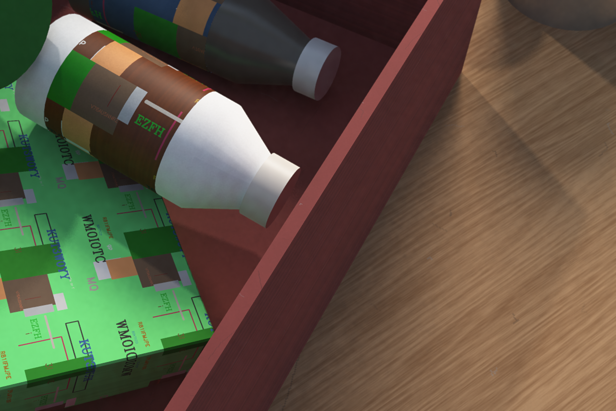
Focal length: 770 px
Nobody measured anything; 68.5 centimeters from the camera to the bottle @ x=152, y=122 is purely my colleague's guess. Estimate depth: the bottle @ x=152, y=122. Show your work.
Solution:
Real size ≈ 11.9 cm
Opposite edges: (37, 56), (286, 200)
Size in pixels = √((286 − 37)² + (200 − 56)²) = 288 px
Distance from the camera = focal length × real size ÷ size in pixels = 770 × 11.9 ÷ 288 = 31.8 cm
